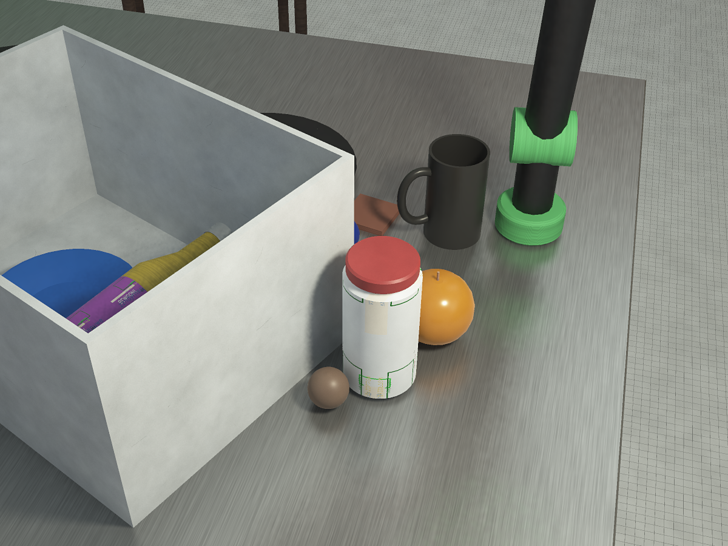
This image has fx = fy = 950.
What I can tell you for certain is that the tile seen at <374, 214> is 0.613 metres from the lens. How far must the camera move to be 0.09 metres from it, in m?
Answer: 0.523
